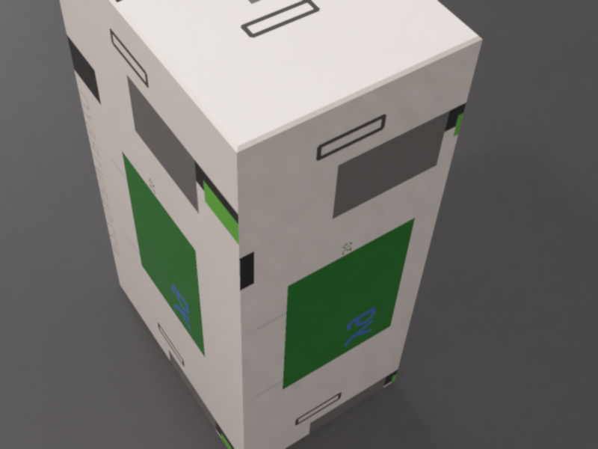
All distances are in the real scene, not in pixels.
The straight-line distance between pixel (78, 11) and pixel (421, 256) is 0.119 m.
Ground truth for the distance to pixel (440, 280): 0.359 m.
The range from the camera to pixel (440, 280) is 0.359 m.
